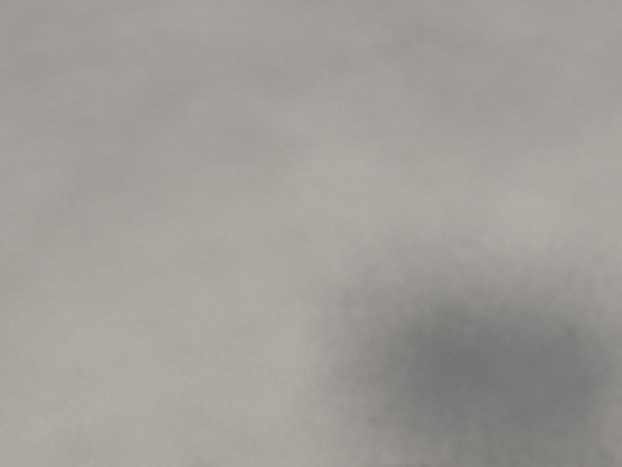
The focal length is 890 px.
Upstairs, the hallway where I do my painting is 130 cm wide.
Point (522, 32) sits 31.1 cm from the camera.
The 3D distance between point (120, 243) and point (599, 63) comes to 17.4 cm.
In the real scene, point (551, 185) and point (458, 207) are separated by 3.1 cm, point to point.
